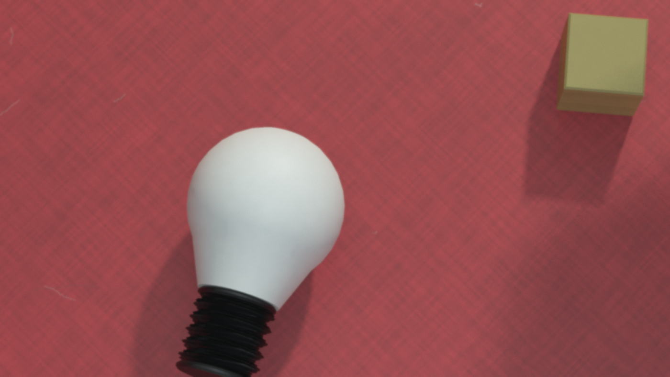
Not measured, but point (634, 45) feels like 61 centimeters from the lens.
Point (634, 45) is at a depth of 66 centimeters.
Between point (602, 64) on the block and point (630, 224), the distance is 5 centimeters.
